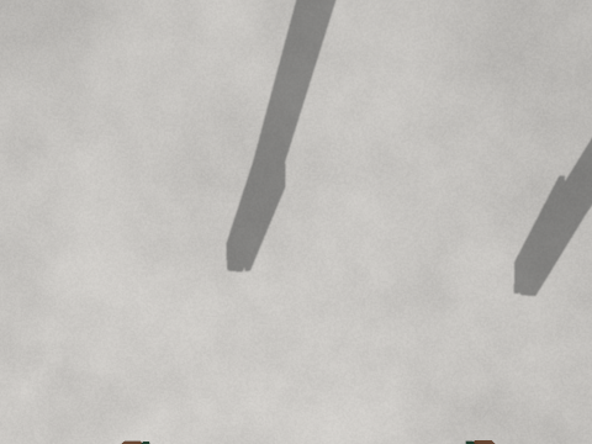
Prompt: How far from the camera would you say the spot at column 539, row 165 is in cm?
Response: ~16.4 cm

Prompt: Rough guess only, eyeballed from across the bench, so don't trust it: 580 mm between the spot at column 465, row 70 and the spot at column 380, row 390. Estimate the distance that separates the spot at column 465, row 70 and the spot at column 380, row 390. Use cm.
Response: ~10.3 cm

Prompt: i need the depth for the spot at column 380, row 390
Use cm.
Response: ~17.1 cm

